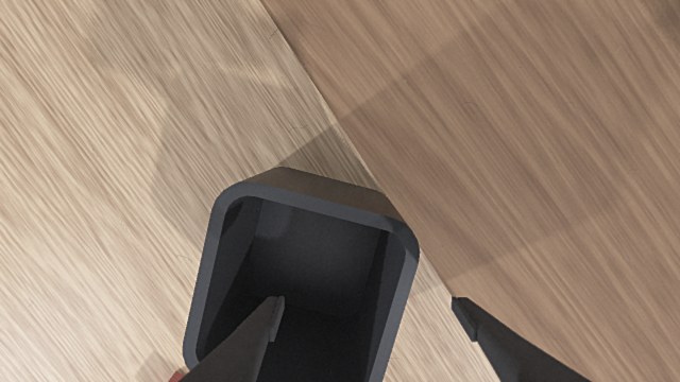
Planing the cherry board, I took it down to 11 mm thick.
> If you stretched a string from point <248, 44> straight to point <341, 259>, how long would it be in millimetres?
About 148 mm.
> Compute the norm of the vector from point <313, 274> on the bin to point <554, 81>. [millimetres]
Approximately 195 mm.
